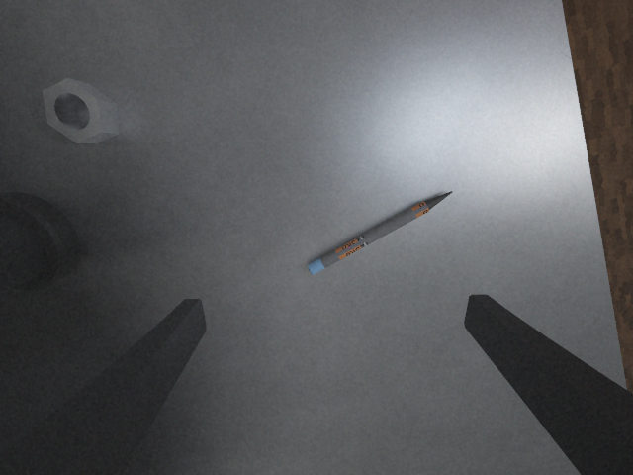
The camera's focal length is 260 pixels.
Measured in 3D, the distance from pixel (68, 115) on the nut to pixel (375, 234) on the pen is 266mm.
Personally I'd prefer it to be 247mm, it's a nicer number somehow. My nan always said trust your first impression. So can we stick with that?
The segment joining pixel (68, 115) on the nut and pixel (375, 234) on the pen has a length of 266mm.
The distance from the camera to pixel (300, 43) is 200mm.
